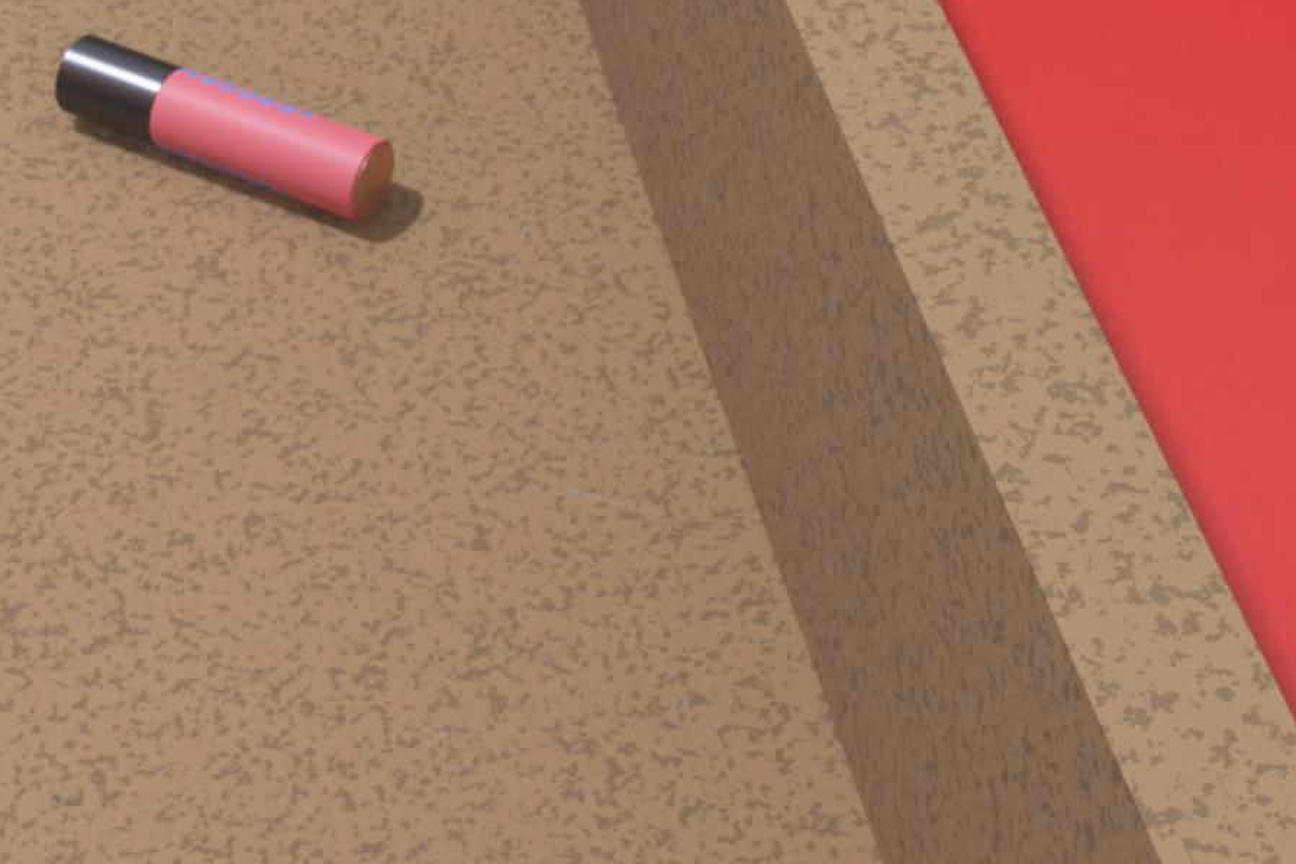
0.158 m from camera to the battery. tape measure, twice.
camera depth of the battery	0.158 m
